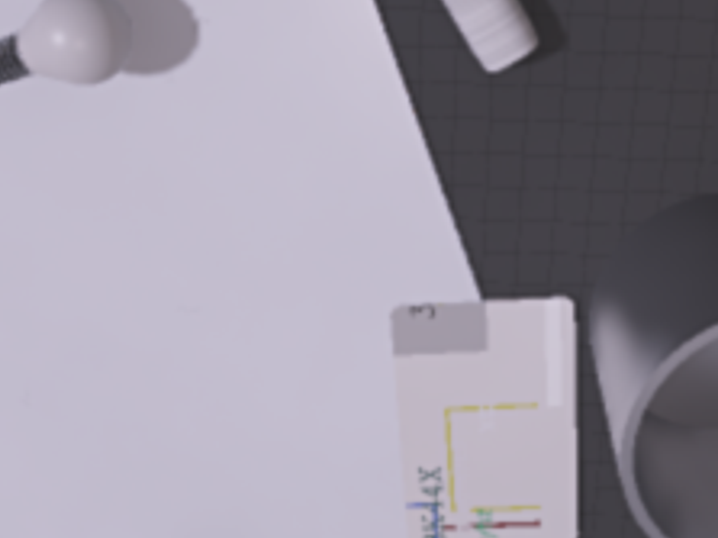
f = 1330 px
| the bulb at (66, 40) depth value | 13 inches |
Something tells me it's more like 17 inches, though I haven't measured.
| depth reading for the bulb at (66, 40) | 13 inches |
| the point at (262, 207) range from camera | 15 inches |
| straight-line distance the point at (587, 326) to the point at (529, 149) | 2 inches |
